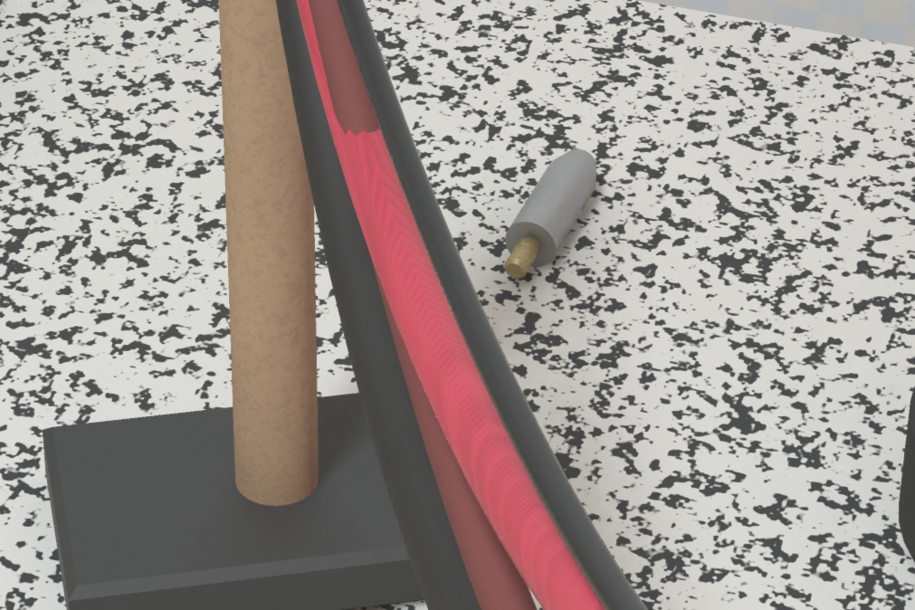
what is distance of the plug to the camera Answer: 775 mm
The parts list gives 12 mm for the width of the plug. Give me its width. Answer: 12 mm
